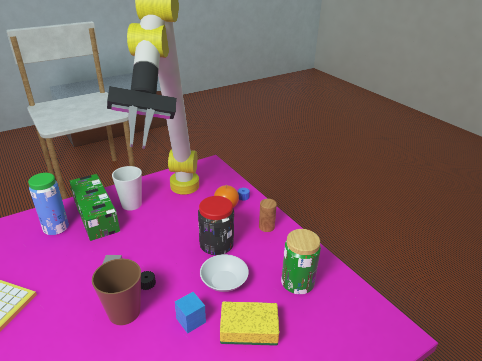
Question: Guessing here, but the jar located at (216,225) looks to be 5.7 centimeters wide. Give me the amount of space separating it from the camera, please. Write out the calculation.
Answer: True size ~ 8.0 cm
Endpoints: (199, 225), (233, 225)
Size in pixels = 233 - 199 = 34 px
Focal length ~ 400 px
Distance = focal length * true size / size in pixels = 400 * 8.0 / 34 = 94.1 cm
